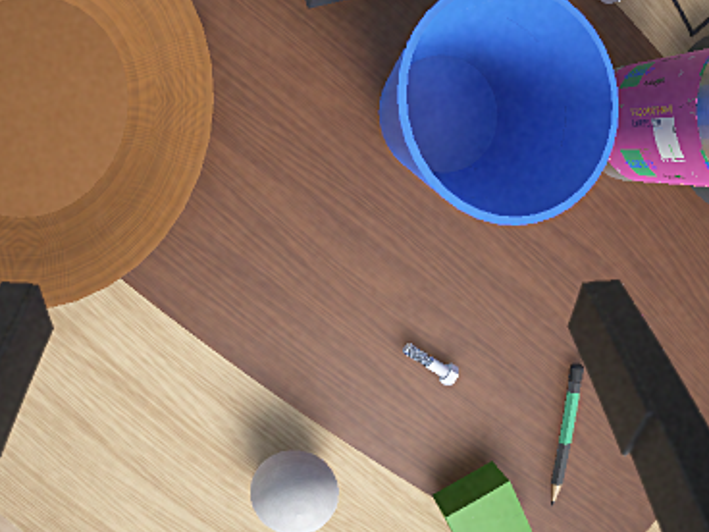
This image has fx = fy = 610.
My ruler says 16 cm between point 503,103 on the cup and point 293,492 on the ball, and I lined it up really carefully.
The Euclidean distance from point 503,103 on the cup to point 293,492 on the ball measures 16 cm.
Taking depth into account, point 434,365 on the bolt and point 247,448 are 8 cm apart.
